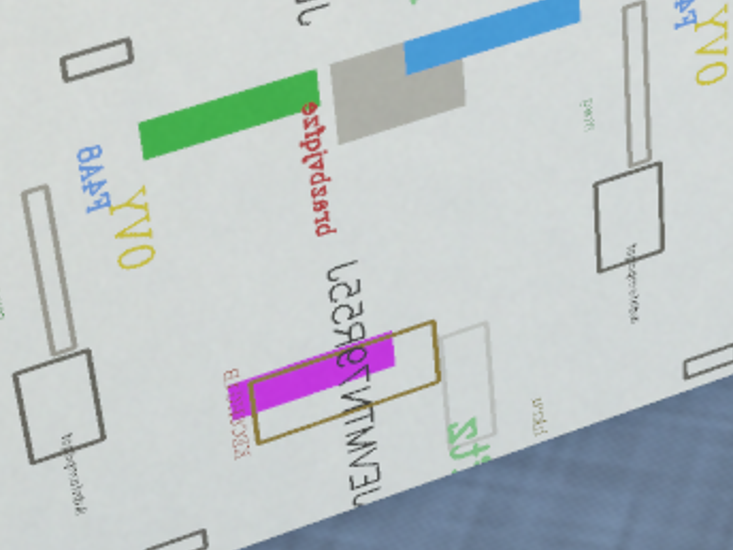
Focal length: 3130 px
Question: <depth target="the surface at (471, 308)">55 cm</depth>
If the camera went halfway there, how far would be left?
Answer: 27.5 cm.

